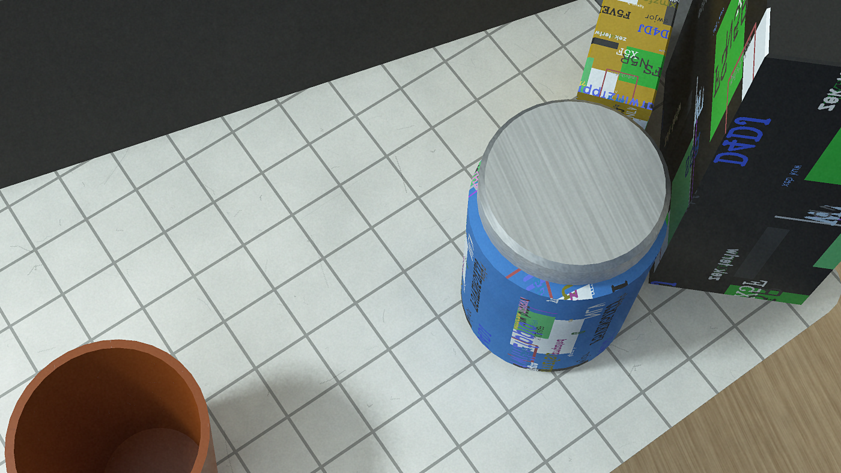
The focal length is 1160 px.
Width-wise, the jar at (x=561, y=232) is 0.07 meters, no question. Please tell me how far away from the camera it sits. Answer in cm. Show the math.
True span ≈ 7.0 cm (given)
Endpoints: (468, 192), (646, 276)
Span in pixels = √((646 − 468)² + (276 − 192)²) = 197 px
Distance = focal length × true span ÷ span in pixels = 1160 × 7.0 ÷ 197 = 41.2 cm
